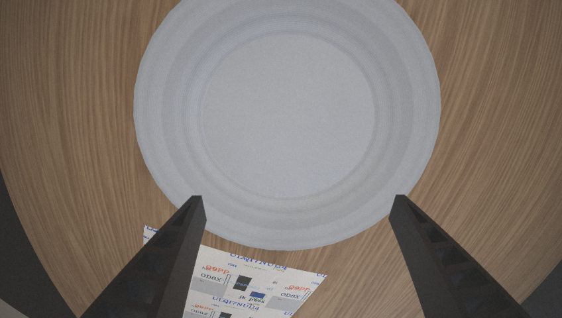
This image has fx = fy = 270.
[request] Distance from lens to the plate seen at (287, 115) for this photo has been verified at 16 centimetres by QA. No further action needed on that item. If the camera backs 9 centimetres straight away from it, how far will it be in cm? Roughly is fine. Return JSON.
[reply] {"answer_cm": 25}
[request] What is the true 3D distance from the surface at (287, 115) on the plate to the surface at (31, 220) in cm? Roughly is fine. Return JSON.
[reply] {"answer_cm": 33}
